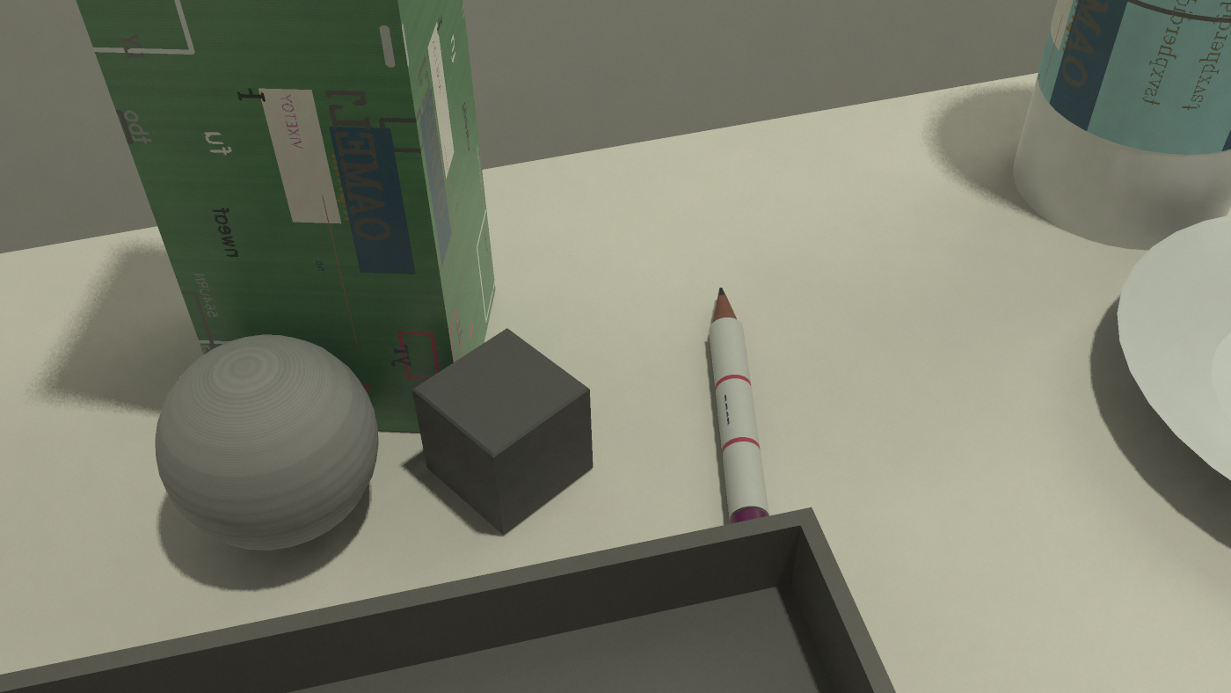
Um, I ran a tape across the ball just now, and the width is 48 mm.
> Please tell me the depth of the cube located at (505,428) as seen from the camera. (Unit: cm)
27.2
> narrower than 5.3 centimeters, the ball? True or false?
true
